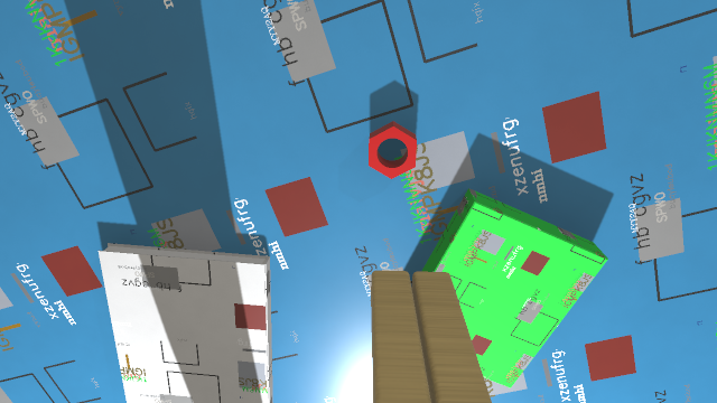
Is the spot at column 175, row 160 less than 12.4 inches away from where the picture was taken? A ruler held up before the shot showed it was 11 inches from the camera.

Yep.

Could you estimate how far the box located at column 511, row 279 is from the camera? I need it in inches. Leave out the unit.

10.6

